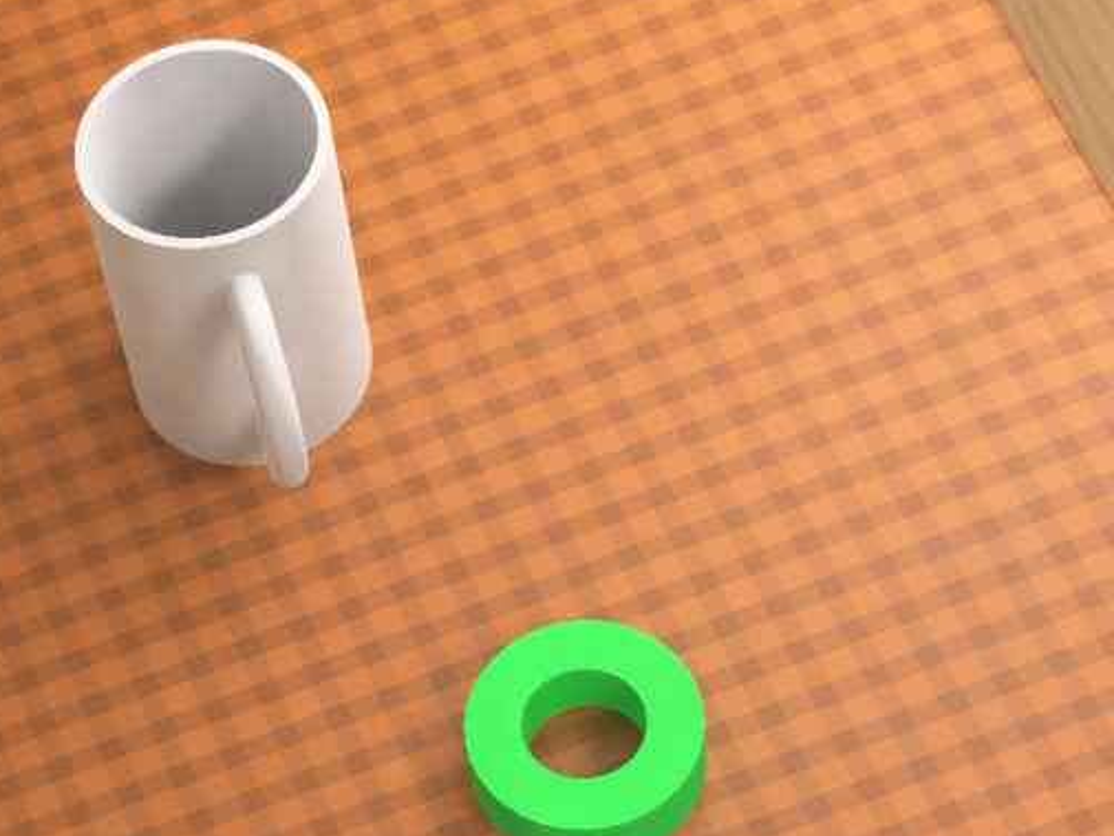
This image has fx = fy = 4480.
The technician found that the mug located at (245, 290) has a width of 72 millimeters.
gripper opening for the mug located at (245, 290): 72 millimeters
